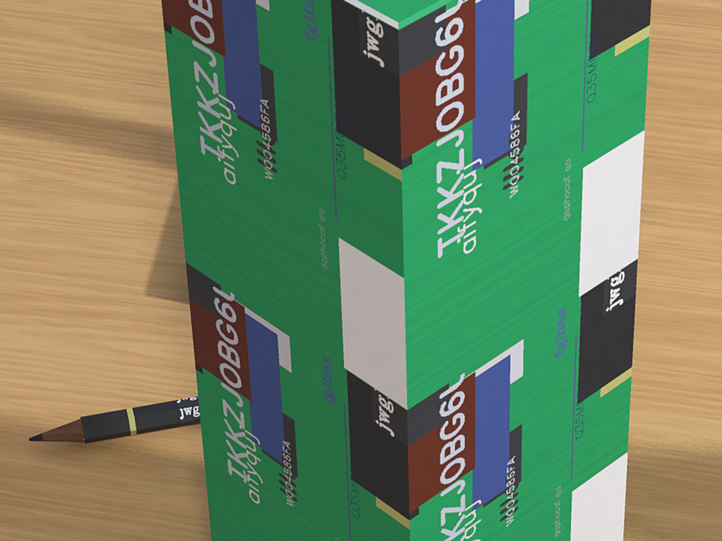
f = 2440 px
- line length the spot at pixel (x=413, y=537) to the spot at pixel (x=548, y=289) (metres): 0.063
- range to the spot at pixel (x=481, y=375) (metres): 0.532
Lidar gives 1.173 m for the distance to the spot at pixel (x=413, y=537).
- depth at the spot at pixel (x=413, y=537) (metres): 1.173
